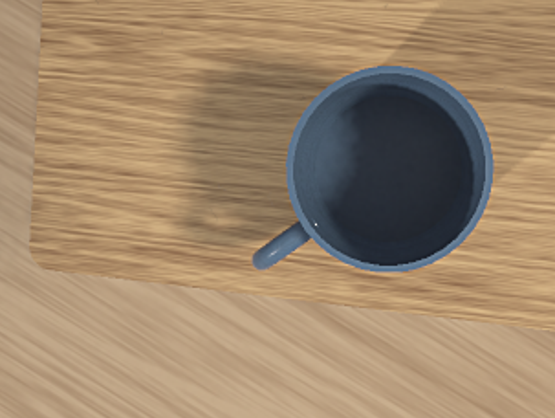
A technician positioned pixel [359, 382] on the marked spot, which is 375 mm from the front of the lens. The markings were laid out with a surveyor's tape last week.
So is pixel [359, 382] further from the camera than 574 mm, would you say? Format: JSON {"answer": false}
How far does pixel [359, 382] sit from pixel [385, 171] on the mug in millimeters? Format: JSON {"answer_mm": 121}
